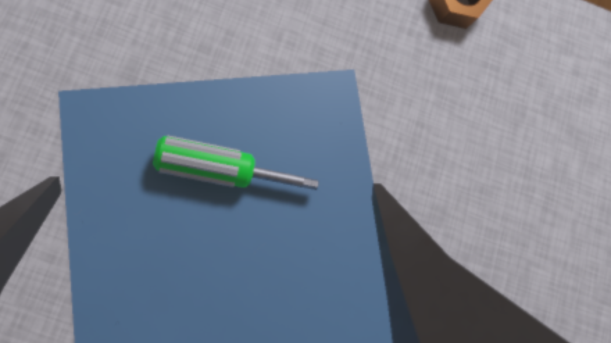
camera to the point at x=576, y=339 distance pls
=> The camera depth at the point at x=576, y=339 is 43 cm.
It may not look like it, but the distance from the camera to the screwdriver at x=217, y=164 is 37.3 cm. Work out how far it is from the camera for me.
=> Relative to the camera, the screwdriver at x=217, y=164 sits at a depth of 37.3 cm.
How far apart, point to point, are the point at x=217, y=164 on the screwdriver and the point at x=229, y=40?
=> The distance from the point at x=217, y=164 on the screwdriver to the point at x=229, y=40 is 9.6 cm.
